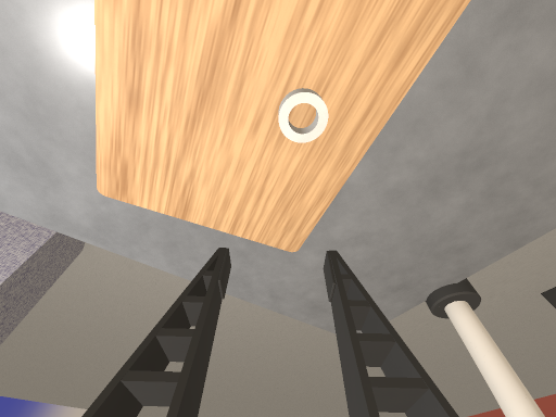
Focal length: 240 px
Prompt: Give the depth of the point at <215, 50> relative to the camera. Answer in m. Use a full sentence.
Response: The z-distance from the camera to the point at <215, 50> is 0.237m.

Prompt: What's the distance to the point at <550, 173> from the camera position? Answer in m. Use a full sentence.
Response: Seen from the camera, the point at <550, 173> lies at a depth of 0.321m.

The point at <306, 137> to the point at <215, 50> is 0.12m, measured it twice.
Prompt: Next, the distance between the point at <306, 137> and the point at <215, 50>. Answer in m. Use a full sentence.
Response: The point at <306, 137> and the point at <215, 50> are 0.12m apart.

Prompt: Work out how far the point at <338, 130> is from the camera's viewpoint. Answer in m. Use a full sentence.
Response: Relative to the camera, the point at <338, 130> sits at a depth of 0.277m.

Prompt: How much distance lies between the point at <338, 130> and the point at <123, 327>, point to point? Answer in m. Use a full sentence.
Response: The Euclidean distance from the point at <338, 130> to the point at <123, 327> measures 2.206m.

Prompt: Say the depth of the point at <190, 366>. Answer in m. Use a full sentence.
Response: The distance between the lens and the point at <190, 366> is 0.078m.

